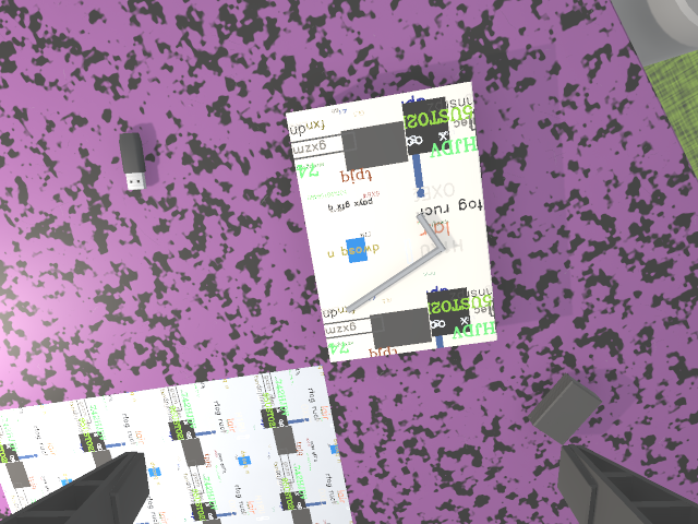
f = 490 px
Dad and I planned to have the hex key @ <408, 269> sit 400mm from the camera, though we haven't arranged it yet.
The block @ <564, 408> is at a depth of 369mm.
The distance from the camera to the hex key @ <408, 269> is 336mm.
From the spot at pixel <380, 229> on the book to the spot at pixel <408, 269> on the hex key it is 33mm.
